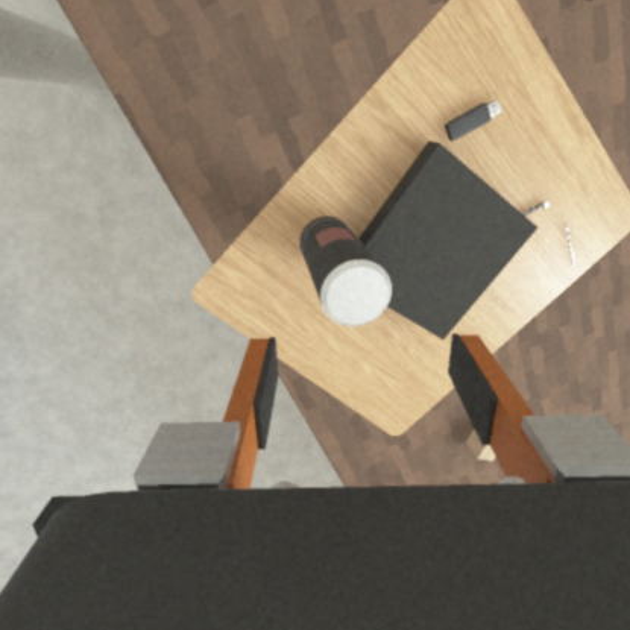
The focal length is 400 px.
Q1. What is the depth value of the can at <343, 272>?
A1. Close to 27.8 cm.

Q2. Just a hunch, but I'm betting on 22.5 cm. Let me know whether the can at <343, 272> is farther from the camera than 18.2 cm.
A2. yep

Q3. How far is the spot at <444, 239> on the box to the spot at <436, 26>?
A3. 18.6 cm

